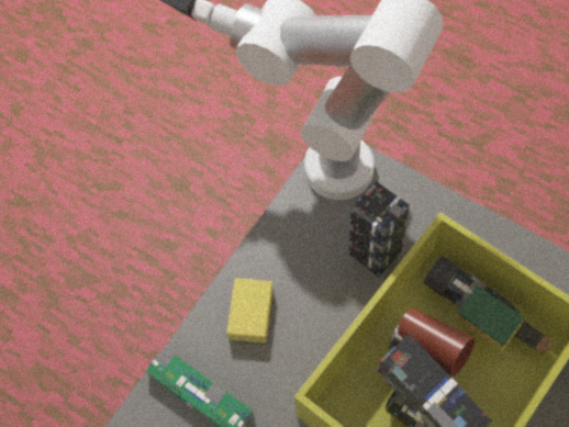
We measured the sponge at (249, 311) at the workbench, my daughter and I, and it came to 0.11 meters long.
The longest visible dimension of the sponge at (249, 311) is 0.11 meters.
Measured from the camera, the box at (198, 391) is 1.48 meters away.
